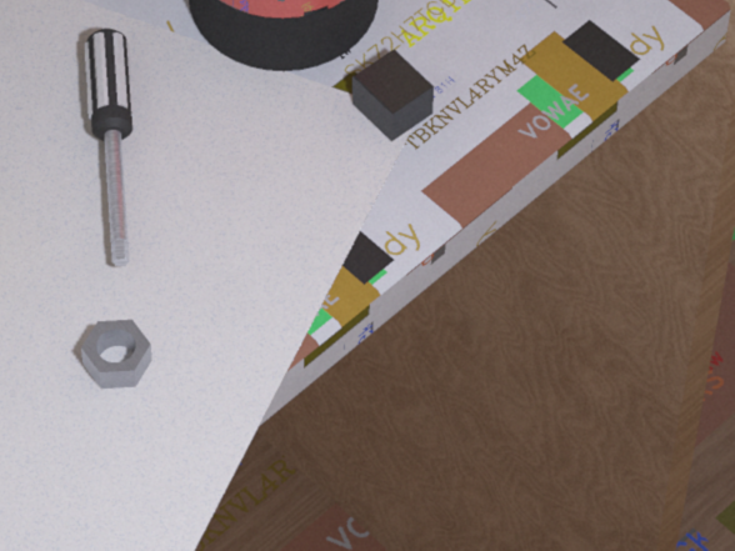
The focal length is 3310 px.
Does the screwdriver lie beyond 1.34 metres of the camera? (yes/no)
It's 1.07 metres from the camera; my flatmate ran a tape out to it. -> No
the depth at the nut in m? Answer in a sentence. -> The camera sees the nut at a depth of 1.03 metres.
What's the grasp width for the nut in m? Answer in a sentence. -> The nut measures 0.02 metres across.
